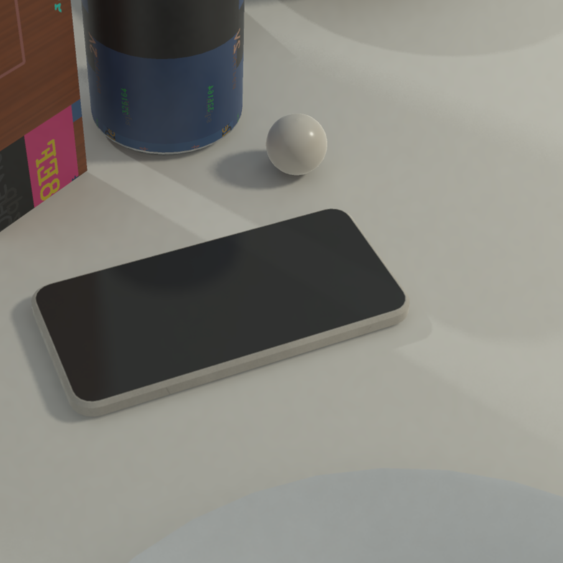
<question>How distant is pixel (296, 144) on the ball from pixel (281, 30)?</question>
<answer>5.1 inches.</answer>
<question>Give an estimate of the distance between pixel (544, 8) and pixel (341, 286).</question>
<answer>10.4 inches.</answer>
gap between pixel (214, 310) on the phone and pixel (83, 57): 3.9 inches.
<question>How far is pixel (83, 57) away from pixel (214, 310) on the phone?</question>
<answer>3.9 inches.</answer>
